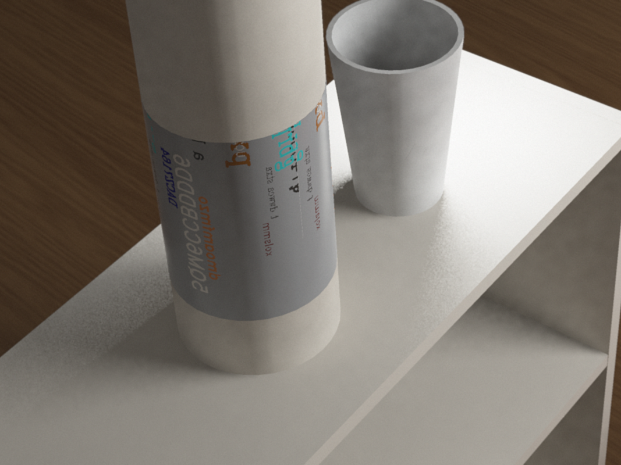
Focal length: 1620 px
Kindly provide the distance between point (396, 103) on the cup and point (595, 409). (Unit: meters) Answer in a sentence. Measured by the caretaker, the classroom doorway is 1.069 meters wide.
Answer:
A straight line from point (396, 103) on the cup to point (595, 409) would be 0.38 meters long.
